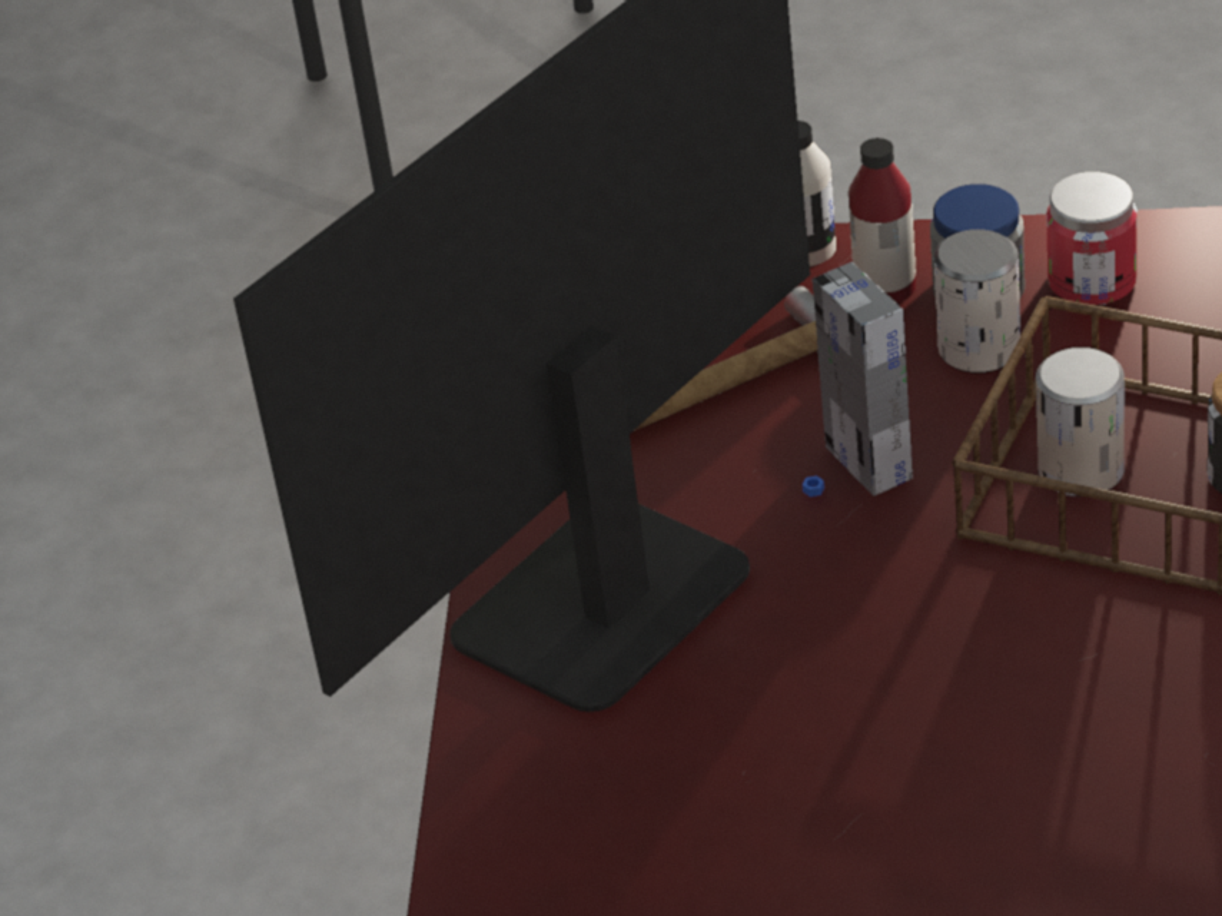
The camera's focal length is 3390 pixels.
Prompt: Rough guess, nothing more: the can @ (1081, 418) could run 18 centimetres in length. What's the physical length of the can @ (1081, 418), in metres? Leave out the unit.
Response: 0.11

